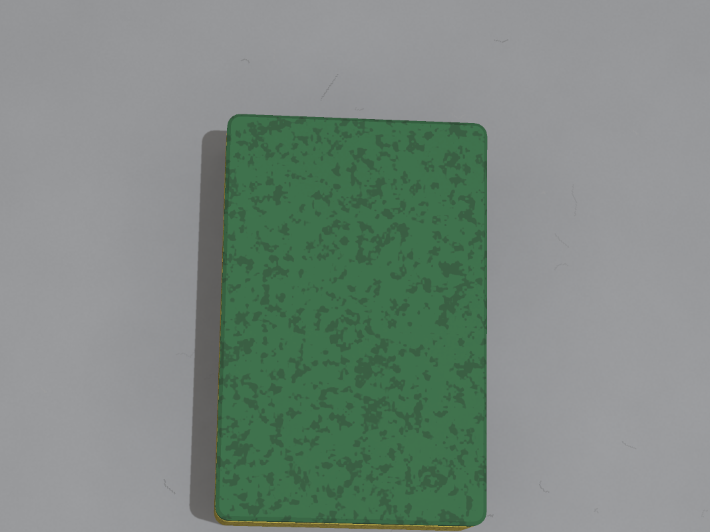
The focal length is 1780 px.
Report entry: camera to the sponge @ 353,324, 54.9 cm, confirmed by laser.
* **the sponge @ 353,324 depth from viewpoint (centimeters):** 54.9
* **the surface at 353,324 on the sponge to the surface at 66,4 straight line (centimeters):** 15.2
